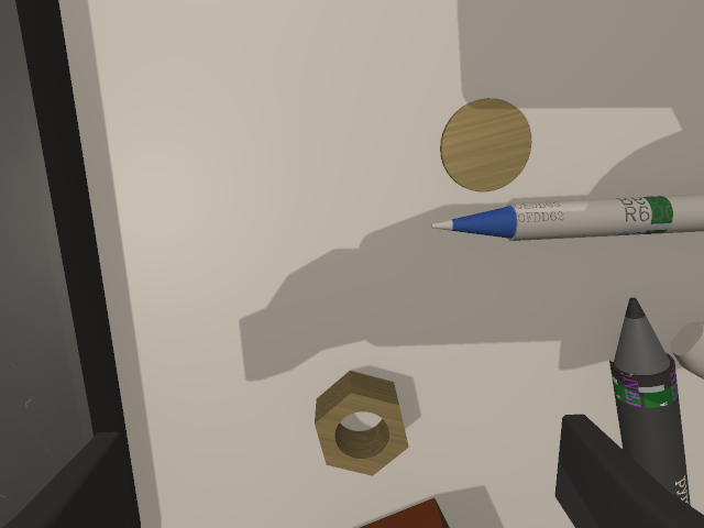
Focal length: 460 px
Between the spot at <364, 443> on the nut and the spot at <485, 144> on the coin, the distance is 10cm.
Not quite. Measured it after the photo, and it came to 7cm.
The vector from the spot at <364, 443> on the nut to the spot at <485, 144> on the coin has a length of 7cm.
